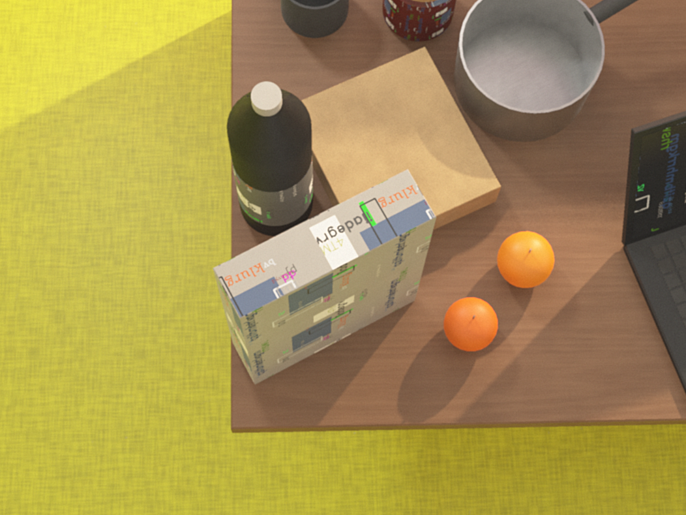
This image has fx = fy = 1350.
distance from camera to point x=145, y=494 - 2.14 m.
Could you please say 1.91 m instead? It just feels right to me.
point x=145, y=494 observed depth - 2.14 m.
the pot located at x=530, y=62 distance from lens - 1.67 m.
